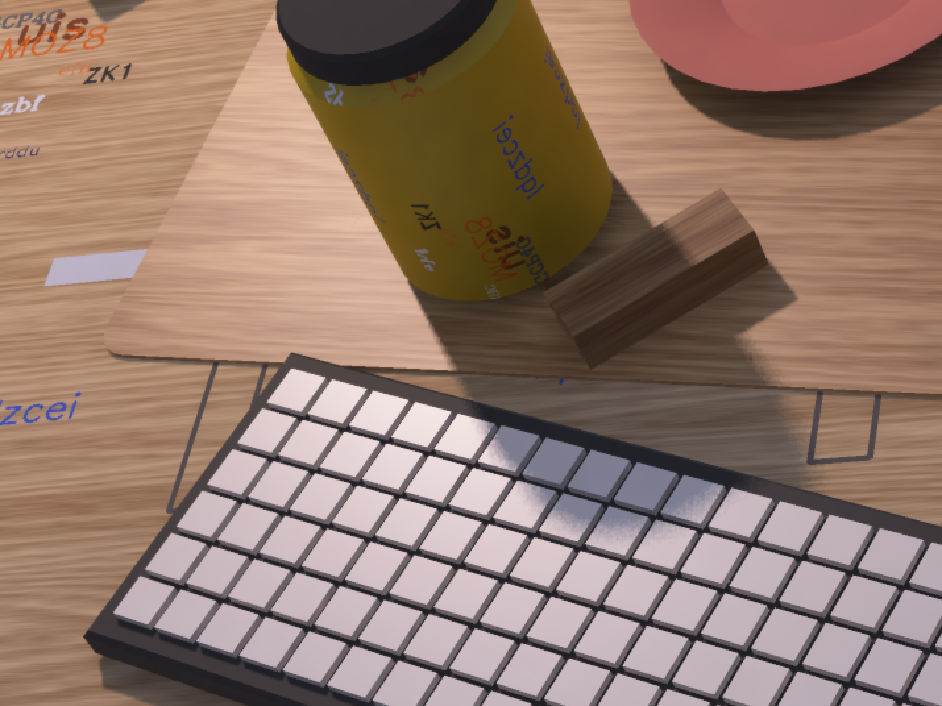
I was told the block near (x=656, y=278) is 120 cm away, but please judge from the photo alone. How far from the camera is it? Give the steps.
Actual span ~ 3.3 cm
Opposite edges: (634, 238), (680, 317)
Span in the image = sqrt((680 - 634)**2 + (317 - 238)**2) = 91 px
Focal length ~ 3040 px
Distance = focal length * actual span / span in the image = 3040 * 3.3 / 91 = 110.2 cm
